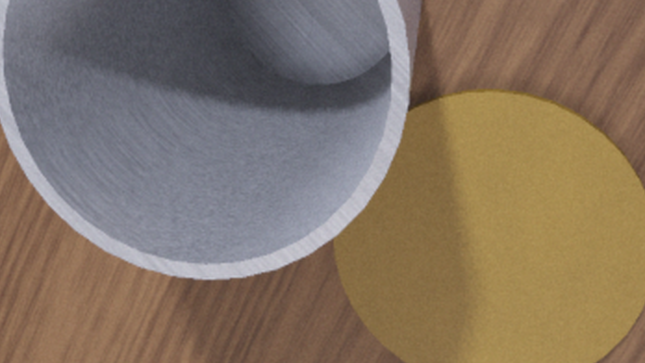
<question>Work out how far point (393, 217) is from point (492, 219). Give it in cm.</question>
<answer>About 2.6cm.</answer>
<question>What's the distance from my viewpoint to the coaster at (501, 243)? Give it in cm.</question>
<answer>About 31.6cm.</answer>
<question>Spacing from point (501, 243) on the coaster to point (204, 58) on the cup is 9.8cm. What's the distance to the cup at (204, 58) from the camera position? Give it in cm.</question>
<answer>About 30.2cm.</answer>
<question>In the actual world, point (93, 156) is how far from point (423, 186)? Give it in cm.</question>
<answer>About 11.7cm.</answer>
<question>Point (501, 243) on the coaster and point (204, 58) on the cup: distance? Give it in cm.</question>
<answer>9.8cm.</answer>
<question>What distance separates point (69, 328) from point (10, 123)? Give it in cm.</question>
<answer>About 16.1cm.</answer>
